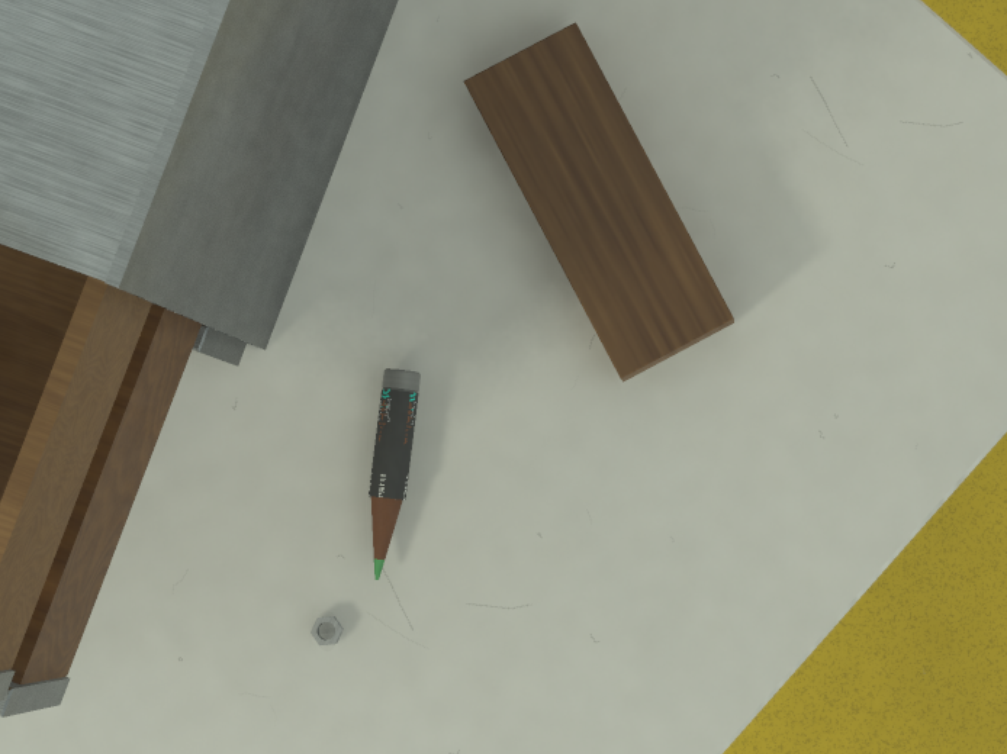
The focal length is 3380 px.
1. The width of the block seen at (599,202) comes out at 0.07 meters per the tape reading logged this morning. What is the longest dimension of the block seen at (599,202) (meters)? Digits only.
0.19
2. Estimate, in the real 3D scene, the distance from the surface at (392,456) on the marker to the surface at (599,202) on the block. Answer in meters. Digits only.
0.18
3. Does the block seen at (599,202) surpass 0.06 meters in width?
yes
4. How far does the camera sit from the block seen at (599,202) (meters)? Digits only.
1.88
